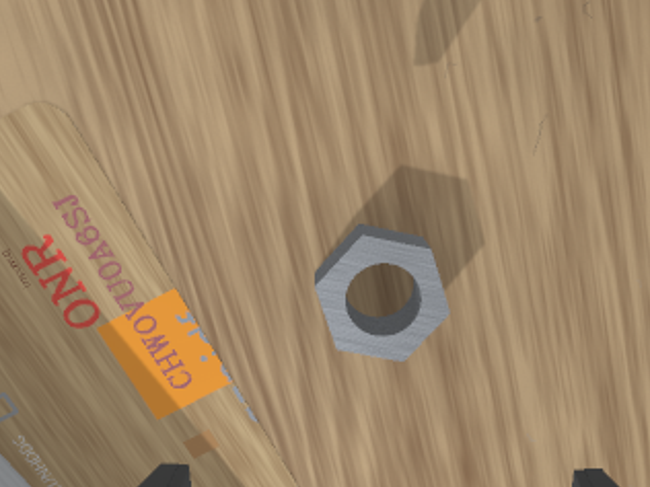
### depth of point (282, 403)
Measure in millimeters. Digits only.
256

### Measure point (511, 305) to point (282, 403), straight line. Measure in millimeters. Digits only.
89

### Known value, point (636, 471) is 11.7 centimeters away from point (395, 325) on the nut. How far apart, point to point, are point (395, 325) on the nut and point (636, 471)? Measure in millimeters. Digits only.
117

